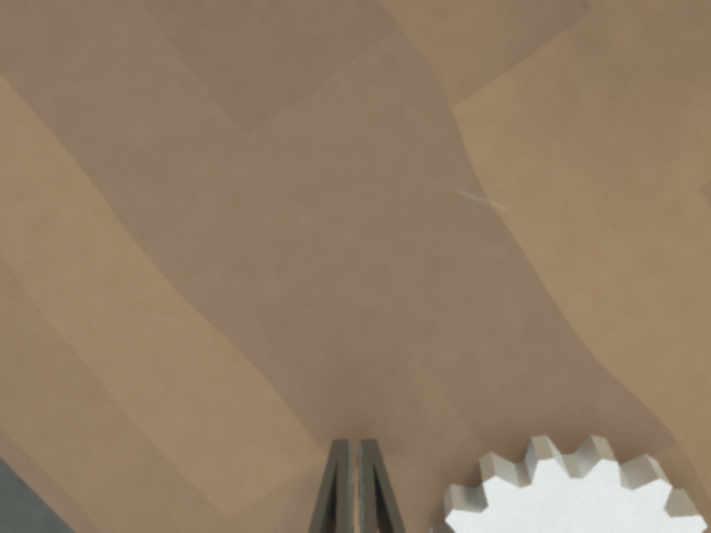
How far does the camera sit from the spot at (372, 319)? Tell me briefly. Depth: 113 mm.
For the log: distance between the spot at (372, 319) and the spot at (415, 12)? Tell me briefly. Around 50 mm, point to point.
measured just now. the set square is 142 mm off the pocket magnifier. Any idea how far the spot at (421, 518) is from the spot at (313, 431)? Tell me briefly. Somewhere around 27 mm.
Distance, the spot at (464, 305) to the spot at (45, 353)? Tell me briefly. The distance is about 77 mm.
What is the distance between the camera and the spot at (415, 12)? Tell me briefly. 97 mm or so.
